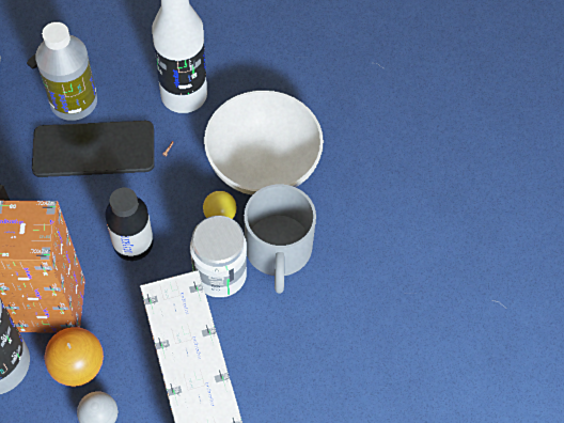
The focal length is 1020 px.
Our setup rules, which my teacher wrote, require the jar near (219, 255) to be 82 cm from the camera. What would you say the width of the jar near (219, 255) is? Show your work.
Distance: about 111.4 cm
Endpoints: (191, 256), (246, 256)
Span in pixels = 246 - 191 = 55 px
Real span = distance * span in pixels / focal length = 111.4 * 55 / 1020 = 6.0 cm
